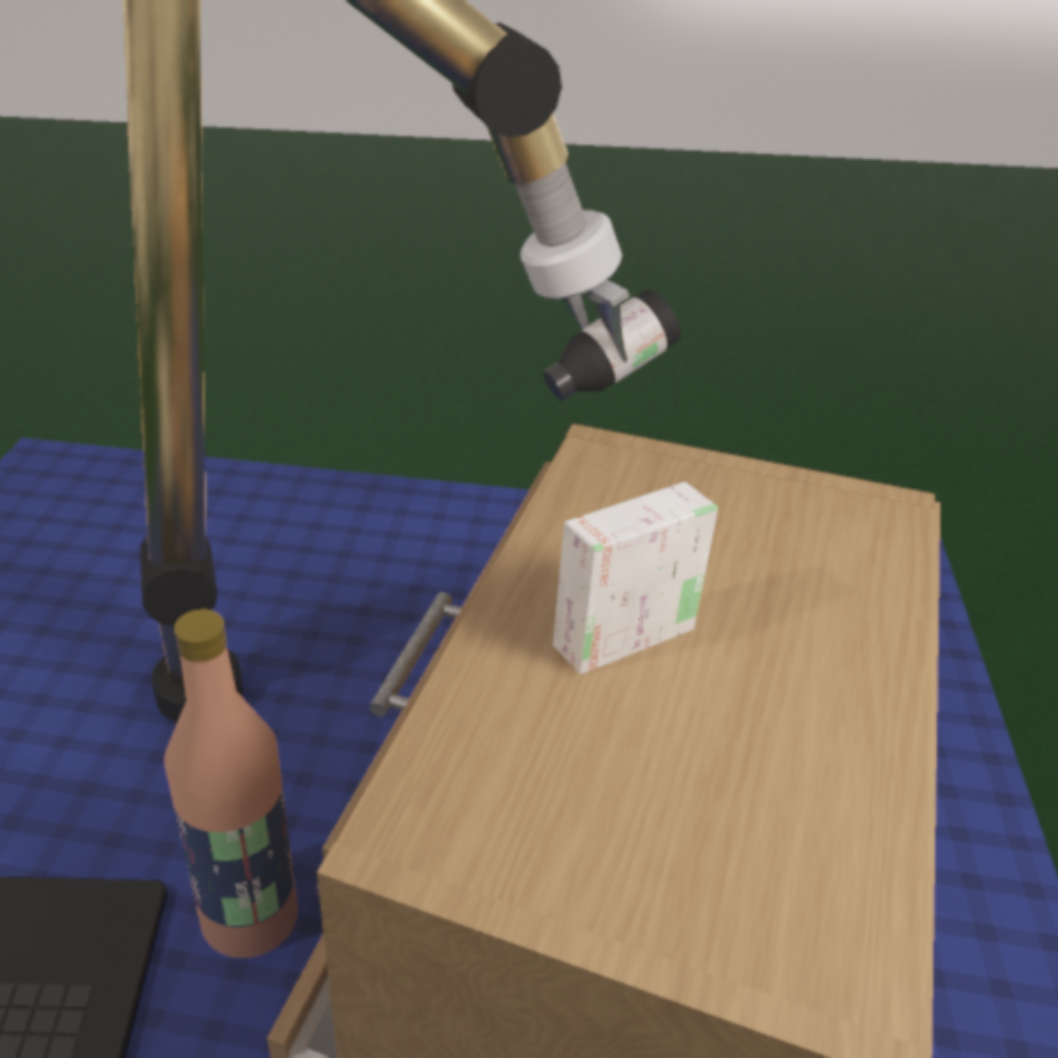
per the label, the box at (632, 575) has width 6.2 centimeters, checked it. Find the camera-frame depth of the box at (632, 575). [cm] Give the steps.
True span = 6.2 cm (your figure)
Opposite edges: (558, 602), (707, 552)
Span in the image = sqrt((707 - 558)^2 + (602 - 552)^2) = 157 px
Focal length: about 1040 px
Distance from the camera = focal length * true span / span in the image = 1040 * 6.2 / 157 = 41.1 cm
